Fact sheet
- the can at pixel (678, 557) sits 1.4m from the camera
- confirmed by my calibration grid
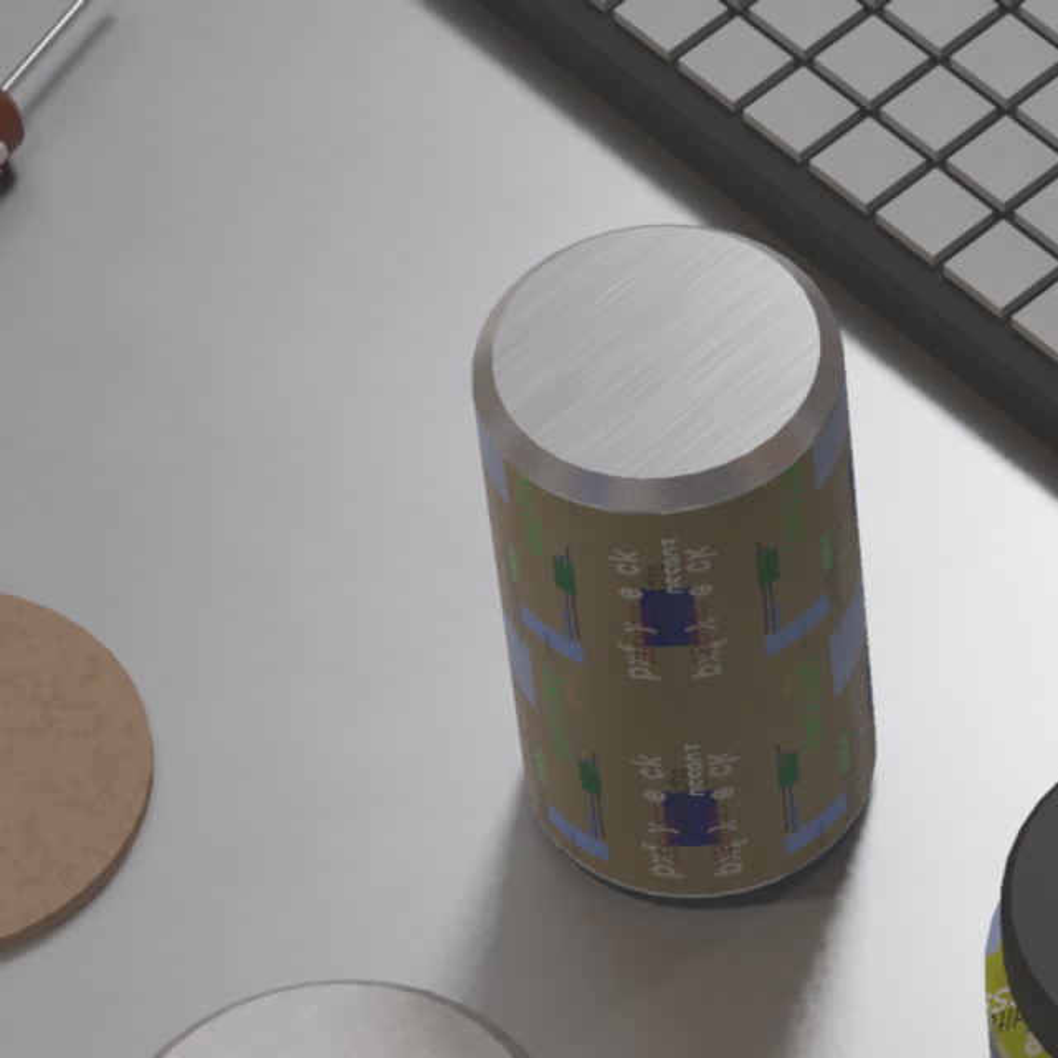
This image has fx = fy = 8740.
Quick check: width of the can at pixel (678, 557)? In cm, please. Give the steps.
Distance from the camera ≈ 140.0 cm (given)
Edges: (500, 585), (858, 536)
Apparent size = √((858 - 500)² + (585 - 536)²) = 361 px
True size = distance from the camera · apparent size / focal length = 140.0 · 361 / 8740 = 5.8 cm
